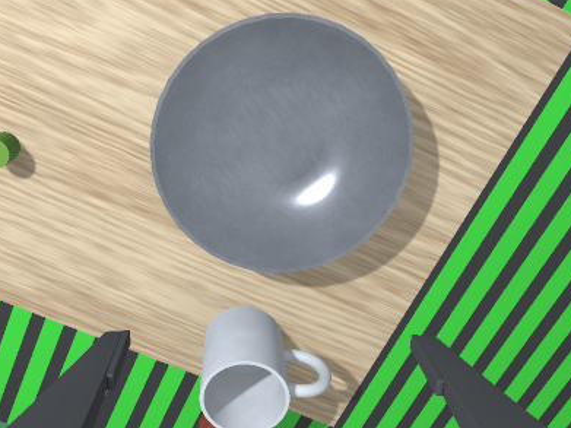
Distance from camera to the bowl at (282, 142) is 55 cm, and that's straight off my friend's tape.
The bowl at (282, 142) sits 55 cm from the camera.
